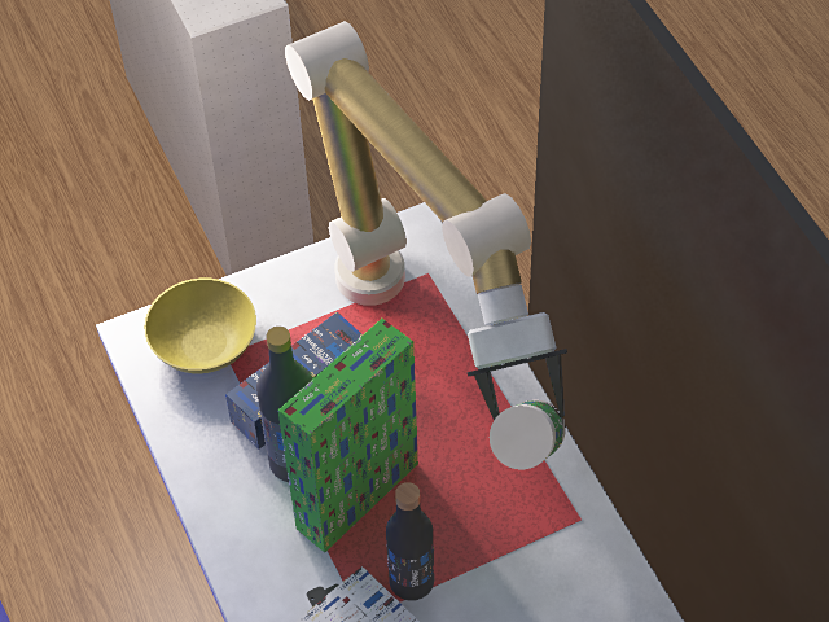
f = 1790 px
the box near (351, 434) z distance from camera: 2.25 metres.
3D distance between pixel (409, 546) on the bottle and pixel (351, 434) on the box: 0.16 metres.
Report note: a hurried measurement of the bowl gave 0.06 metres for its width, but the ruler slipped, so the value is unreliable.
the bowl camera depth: 2.62 metres.
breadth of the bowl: 0.16 metres.
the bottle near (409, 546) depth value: 2.25 metres.
